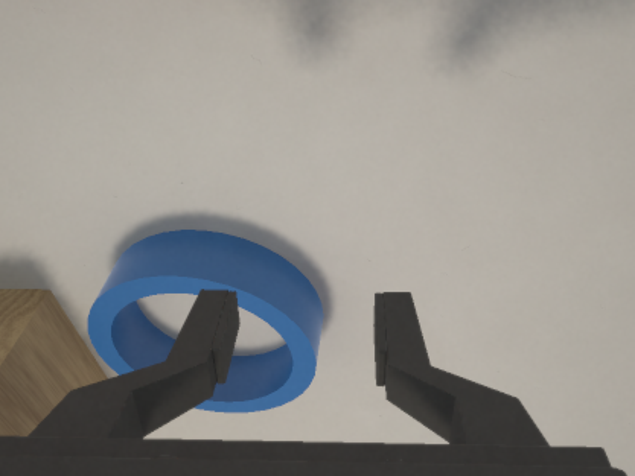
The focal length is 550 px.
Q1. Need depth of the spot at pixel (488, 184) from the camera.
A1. 187 mm

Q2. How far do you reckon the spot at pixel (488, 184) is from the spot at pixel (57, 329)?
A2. 205 mm

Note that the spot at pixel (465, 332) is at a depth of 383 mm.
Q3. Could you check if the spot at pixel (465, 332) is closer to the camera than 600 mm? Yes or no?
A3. yes

